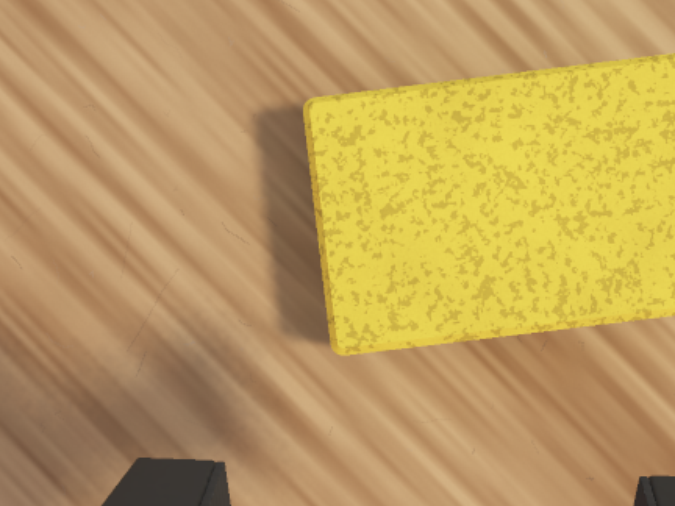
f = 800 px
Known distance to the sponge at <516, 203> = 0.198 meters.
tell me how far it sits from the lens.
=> 0.198 meters.
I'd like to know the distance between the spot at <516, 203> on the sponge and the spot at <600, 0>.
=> About 0.074 meters.
